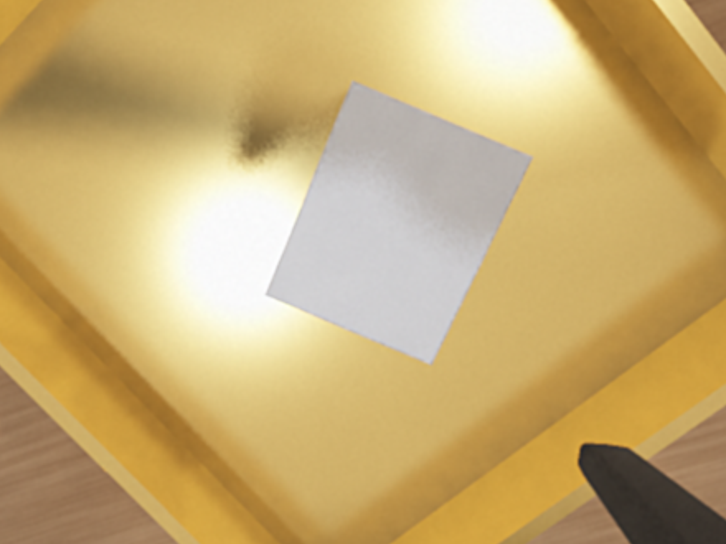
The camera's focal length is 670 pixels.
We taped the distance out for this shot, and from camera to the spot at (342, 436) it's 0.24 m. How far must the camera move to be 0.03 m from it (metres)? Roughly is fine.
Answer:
0.21 m.
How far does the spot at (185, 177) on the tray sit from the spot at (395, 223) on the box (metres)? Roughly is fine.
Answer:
Around 0.08 m.
